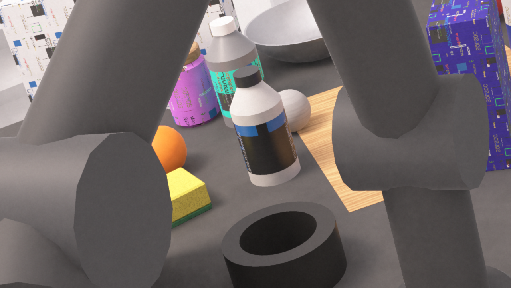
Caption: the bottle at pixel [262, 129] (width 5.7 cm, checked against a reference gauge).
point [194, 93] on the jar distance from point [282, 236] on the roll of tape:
36.8 cm
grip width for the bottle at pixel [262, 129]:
5.7 cm
